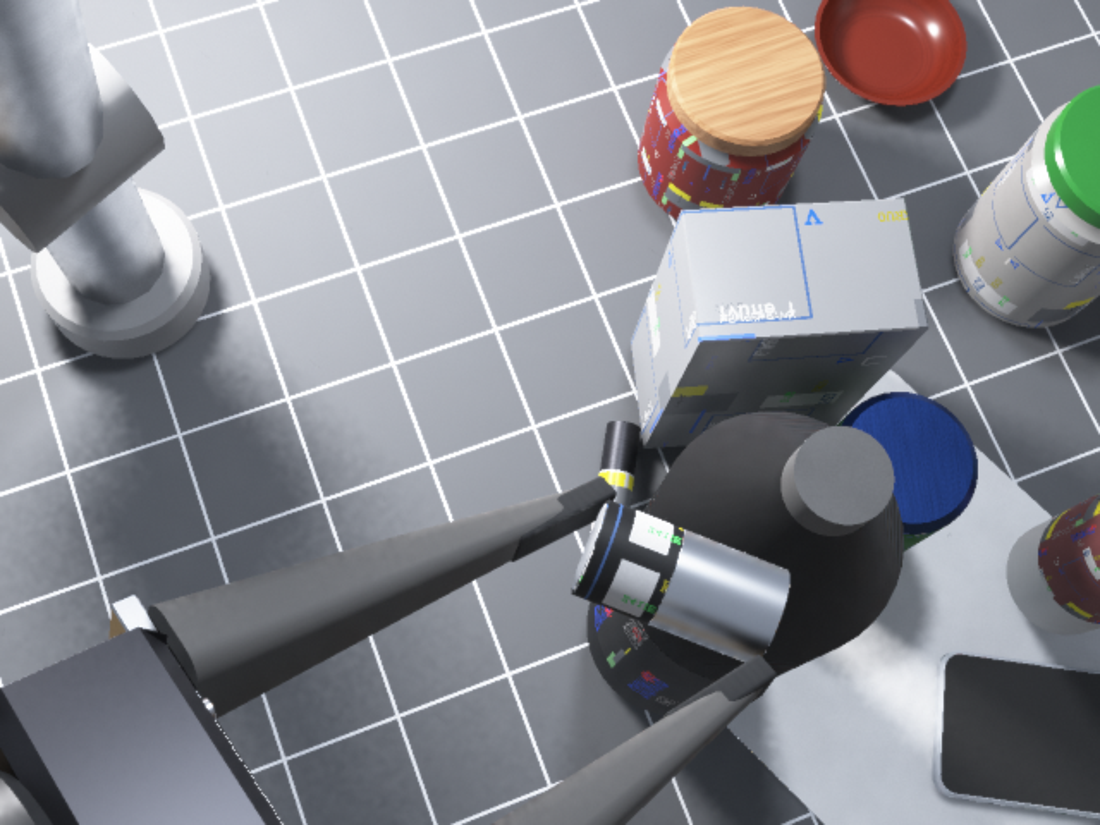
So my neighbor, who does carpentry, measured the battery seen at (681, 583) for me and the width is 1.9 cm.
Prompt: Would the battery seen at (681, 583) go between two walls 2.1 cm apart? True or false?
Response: True.

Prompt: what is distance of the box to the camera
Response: Roughly 43.4 cm.

